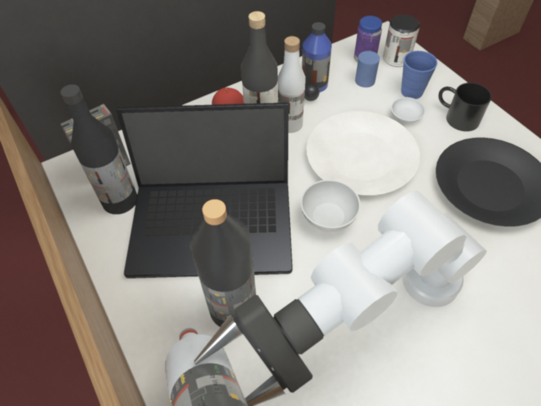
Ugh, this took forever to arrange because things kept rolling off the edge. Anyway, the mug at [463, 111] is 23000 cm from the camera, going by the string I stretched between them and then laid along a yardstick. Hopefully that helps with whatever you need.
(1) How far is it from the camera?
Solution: That 23000 cm doesn't fit this picture. I'd estimate 109 cm.
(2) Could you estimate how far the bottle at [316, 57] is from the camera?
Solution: 113.1 cm
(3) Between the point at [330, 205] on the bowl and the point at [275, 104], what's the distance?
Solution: 24.6 cm
